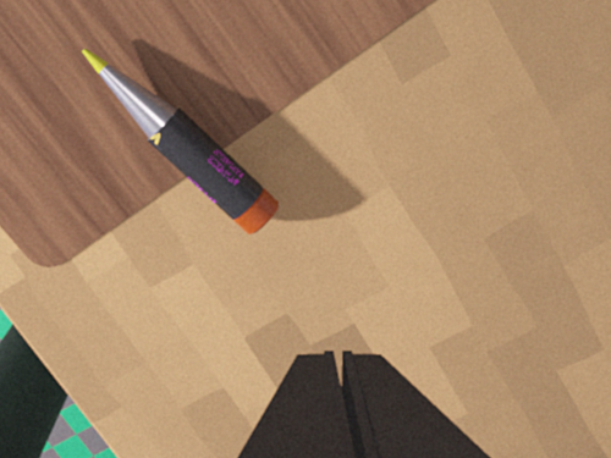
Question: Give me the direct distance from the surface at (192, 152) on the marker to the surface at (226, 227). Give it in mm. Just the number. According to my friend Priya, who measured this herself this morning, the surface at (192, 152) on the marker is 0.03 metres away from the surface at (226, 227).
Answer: 30

